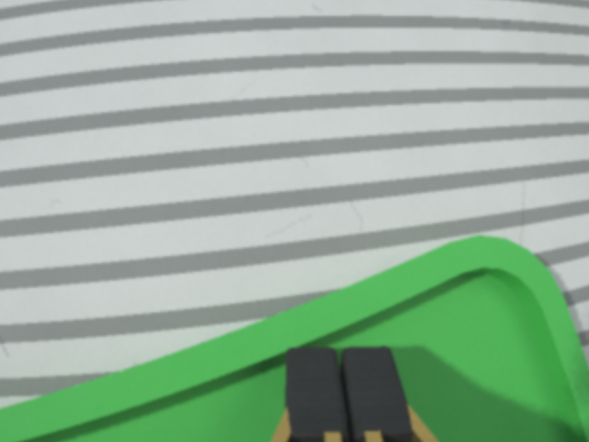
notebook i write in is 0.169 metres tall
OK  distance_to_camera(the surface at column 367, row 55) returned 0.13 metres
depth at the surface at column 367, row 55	0.13 metres
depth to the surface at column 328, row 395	0.084 metres
